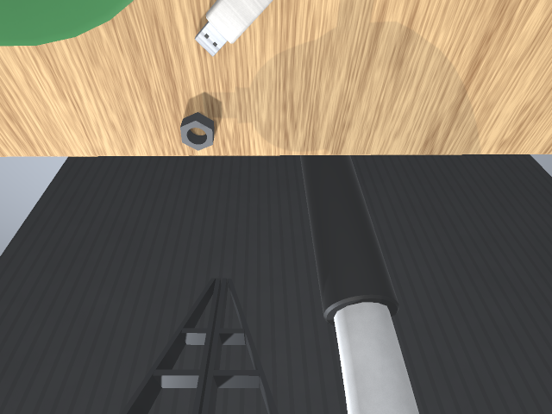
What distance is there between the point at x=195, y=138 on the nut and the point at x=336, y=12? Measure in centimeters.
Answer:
10.8 centimeters
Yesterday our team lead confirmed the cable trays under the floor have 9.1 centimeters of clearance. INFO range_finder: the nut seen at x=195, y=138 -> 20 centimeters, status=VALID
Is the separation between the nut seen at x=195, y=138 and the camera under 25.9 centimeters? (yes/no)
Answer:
Yes
